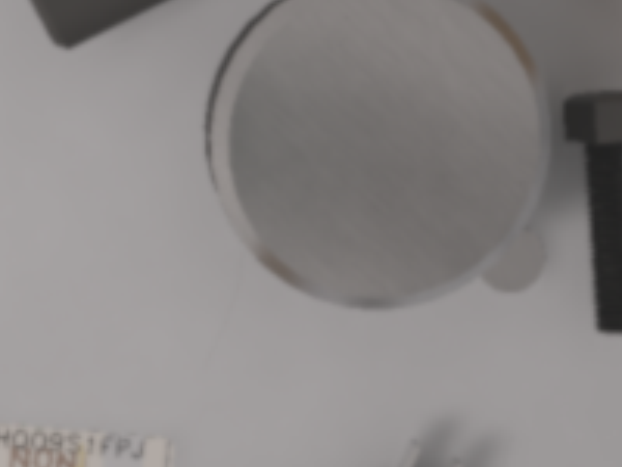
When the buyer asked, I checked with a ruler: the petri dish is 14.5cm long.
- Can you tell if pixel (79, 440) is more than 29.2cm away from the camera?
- Yes.
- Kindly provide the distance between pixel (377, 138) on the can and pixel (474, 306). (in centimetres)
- Around 7.1cm.
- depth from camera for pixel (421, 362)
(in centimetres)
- Around 36.5cm.
